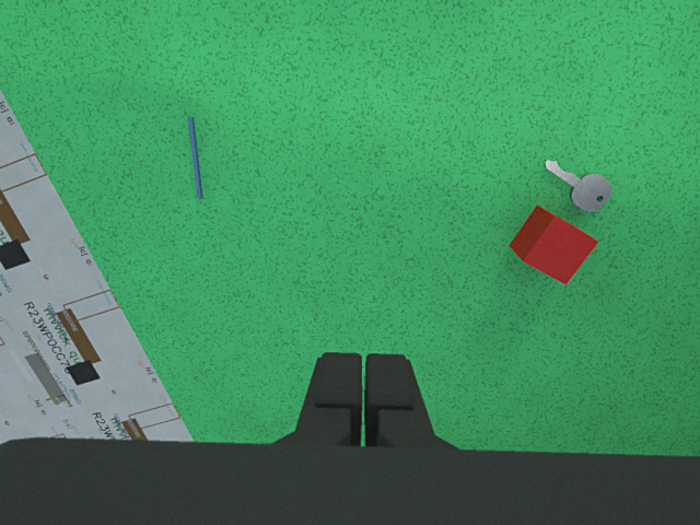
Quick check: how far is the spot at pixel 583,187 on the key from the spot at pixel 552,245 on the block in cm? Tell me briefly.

~4.8 centimetres

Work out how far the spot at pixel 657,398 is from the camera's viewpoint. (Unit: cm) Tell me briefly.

About 35.3 centimetres.

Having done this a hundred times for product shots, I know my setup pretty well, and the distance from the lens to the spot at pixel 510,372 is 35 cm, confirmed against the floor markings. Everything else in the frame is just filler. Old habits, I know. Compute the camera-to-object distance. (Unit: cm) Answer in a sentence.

The camera is 35 centimetres from the spot at pixel 510,372.

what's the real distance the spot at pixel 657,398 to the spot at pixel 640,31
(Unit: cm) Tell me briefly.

25.6 centimetres

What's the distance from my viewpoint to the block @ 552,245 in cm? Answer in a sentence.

The depth is 28.3 centimetres.

